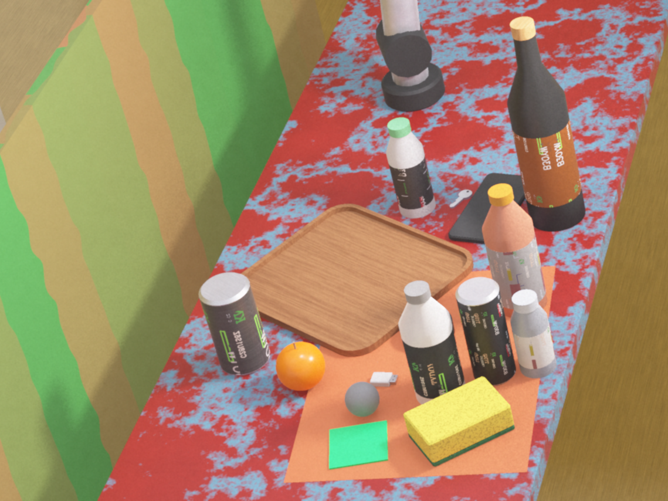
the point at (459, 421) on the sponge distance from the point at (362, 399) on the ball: 0.5 ft
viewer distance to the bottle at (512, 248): 8.7 ft
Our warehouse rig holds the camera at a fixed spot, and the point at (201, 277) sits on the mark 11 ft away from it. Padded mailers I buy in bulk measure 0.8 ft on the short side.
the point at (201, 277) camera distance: 11 ft
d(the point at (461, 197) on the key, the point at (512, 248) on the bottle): 1 ft
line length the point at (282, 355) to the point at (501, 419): 1 ft
